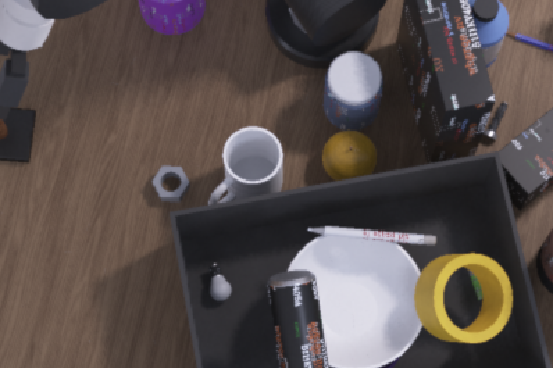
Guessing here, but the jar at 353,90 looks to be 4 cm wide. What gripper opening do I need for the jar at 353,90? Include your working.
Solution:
Distance ≈ 187.4 cm
Opposite edges: (324, 90), (381, 90)
Span in the image = 381 - 324 = 57 px
Focal length ≈ 1610 px
Physical span = distance * span in the image / focal length = 187.4 * 57 / 1610 = 6.6 cm
